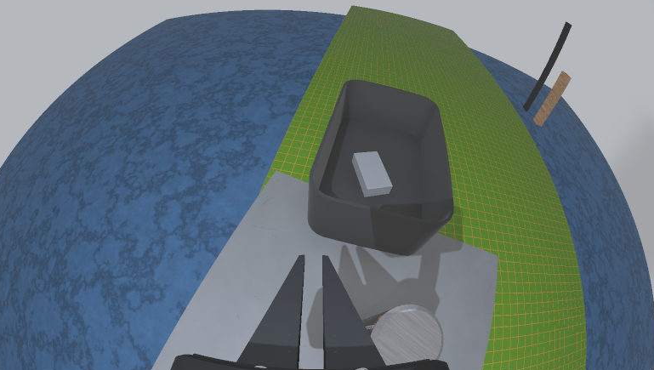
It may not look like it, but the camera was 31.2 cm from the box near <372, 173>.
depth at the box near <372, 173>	31.2 cm
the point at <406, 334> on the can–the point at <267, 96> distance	166.8 cm
